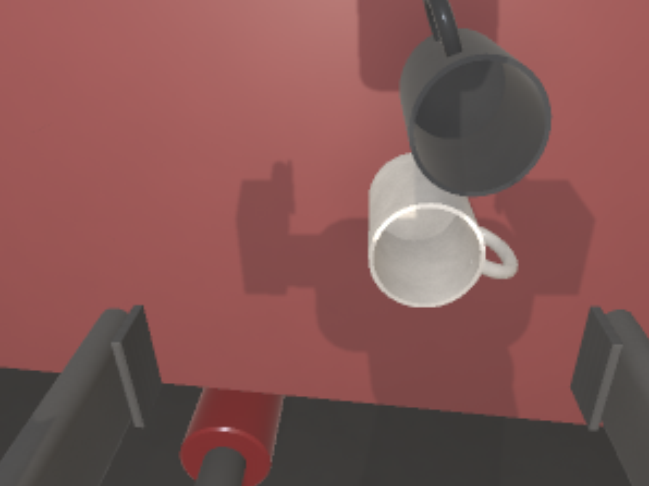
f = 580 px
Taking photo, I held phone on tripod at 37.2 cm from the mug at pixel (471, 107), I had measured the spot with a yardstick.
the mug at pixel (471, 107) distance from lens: 37.2 cm
